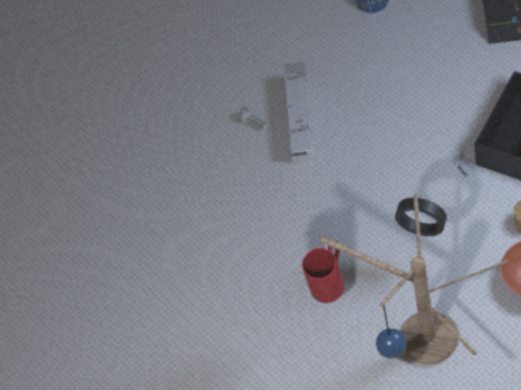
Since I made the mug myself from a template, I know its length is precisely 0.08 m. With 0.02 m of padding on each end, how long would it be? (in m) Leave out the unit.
0.12
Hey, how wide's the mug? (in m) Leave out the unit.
0.05
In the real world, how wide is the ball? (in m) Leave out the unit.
0.04
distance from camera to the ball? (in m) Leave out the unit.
2.74
